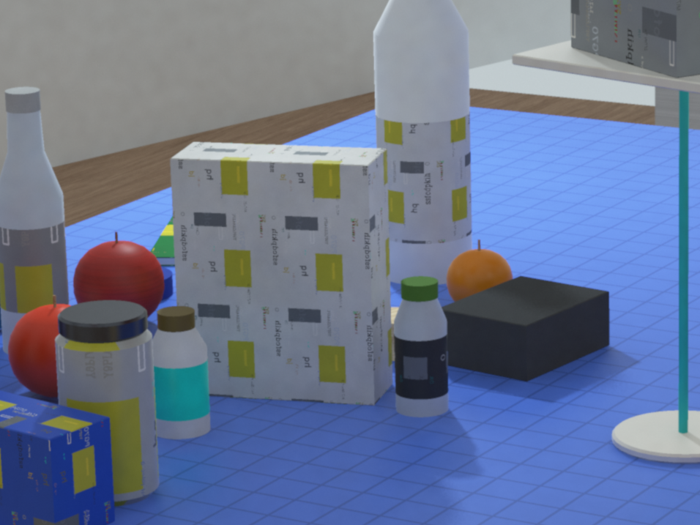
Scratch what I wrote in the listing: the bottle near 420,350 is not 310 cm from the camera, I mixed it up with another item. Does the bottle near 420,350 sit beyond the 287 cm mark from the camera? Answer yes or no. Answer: no
